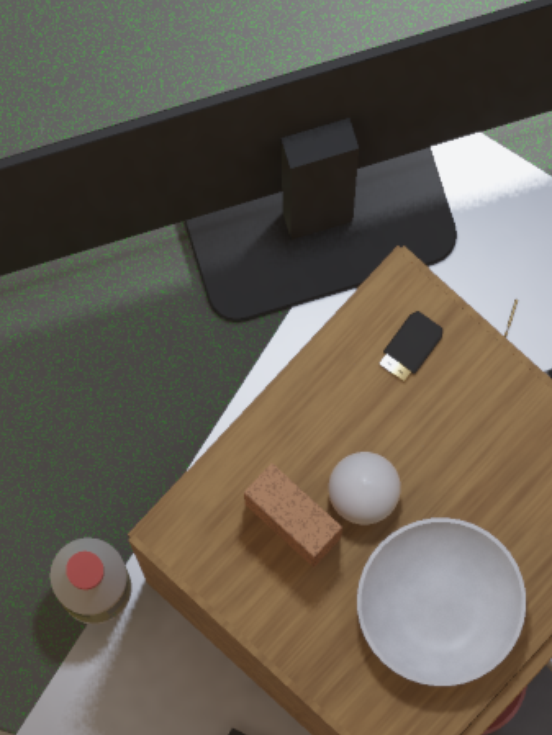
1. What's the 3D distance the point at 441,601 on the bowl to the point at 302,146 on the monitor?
0.37 meters
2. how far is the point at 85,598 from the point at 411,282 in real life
0.39 meters
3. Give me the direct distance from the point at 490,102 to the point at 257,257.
0.27 meters
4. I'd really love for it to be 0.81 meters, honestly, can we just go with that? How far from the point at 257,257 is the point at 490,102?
0.27 meters
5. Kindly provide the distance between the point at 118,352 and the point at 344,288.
0.2 meters
